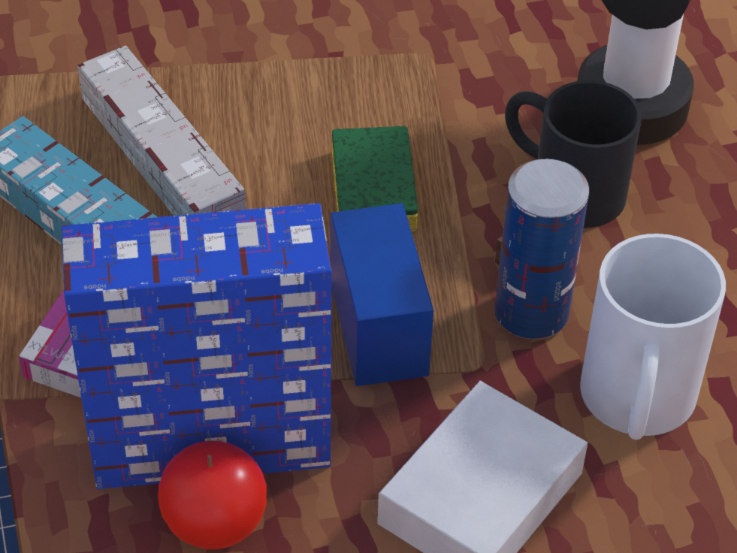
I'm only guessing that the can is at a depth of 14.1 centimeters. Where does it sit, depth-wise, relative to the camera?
About 120.7 centimeters.

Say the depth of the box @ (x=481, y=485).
I'd say 116.2 centimeters.

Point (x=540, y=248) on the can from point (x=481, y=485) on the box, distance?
Around 16.6 centimeters.

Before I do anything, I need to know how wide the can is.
5.2 centimeters or so.

